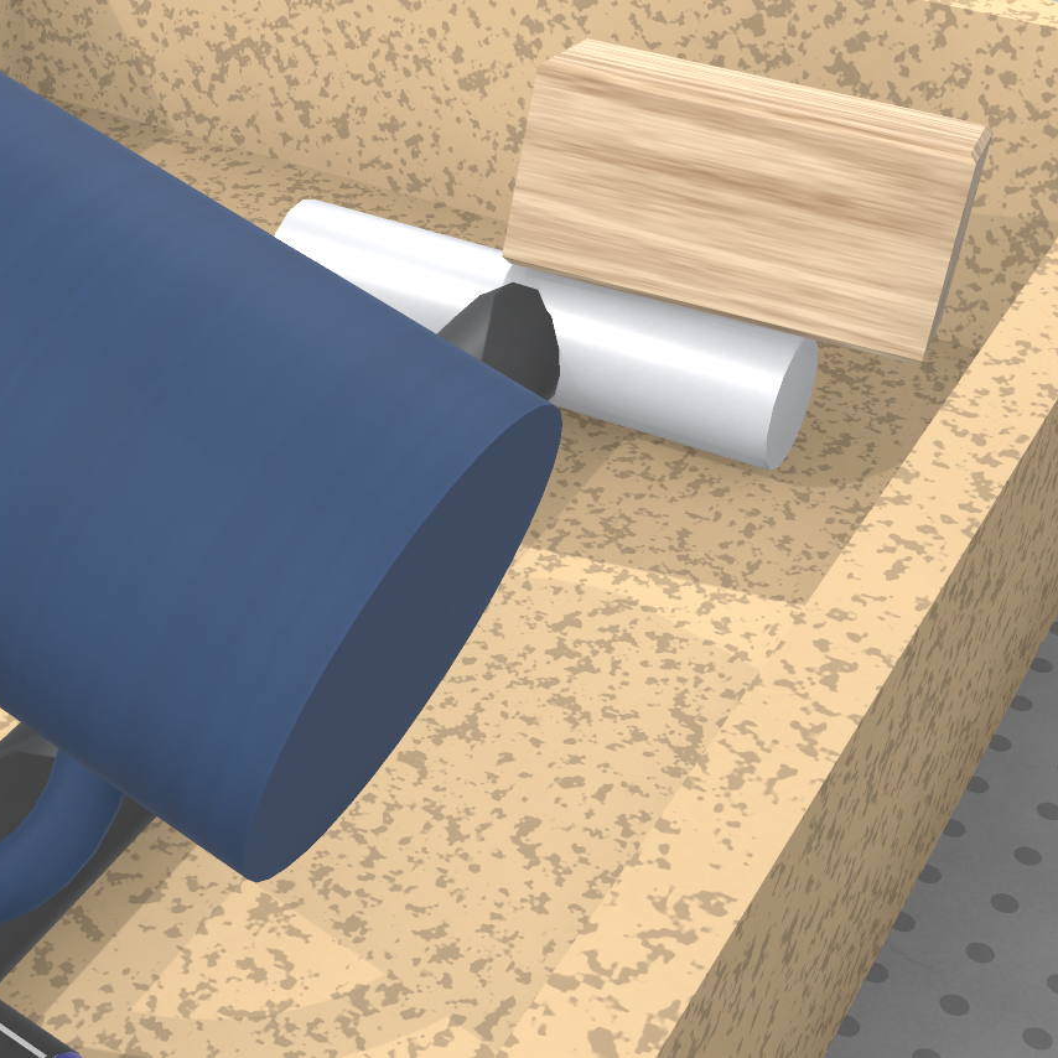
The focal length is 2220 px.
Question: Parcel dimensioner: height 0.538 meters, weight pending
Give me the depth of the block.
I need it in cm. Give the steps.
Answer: Real size ≈ 4.7 cm
Endpoints: (711, 312), (770, 78)
Apparent size = √((770 − 711)² + (312 − 78)²) = 241 px
Depth = focal length × real size / apparent size = 2220 × 4.7 / 241 = 43.3 cm
